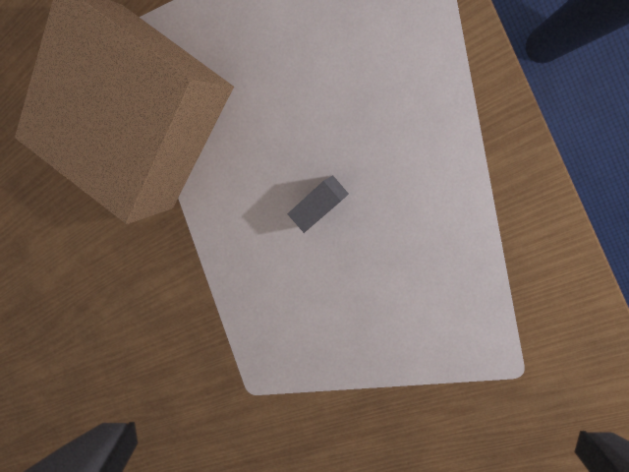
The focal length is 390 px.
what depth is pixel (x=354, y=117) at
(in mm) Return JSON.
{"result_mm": 354}
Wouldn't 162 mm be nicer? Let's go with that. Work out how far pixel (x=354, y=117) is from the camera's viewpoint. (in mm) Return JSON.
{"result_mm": 354}
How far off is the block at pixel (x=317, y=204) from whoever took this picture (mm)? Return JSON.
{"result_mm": 349}
